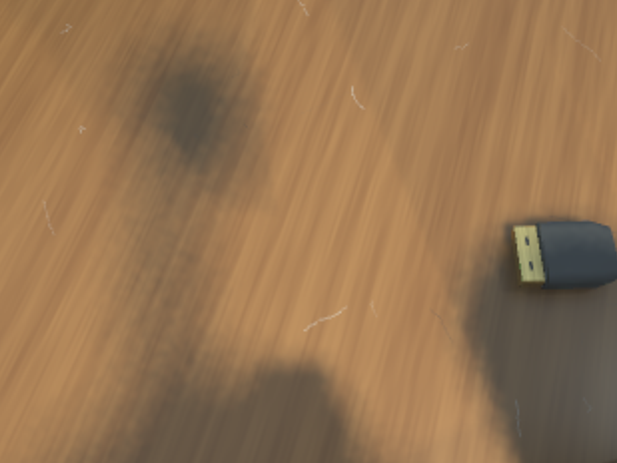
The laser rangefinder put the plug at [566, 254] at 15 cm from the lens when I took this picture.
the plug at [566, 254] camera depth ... 15 cm
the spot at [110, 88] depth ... 19 cm
